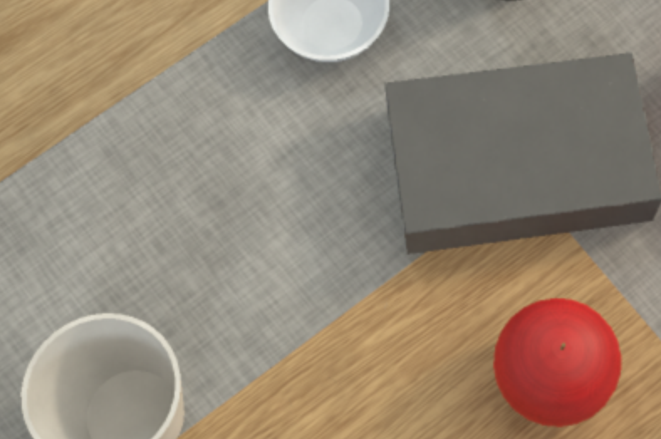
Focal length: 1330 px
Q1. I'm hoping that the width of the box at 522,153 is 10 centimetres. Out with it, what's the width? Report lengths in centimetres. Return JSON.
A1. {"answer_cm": 11.5}

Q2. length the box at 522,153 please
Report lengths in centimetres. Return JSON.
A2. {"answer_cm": 16.9}

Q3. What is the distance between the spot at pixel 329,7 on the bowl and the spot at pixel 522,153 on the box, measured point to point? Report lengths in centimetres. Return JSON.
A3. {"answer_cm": 19.2}

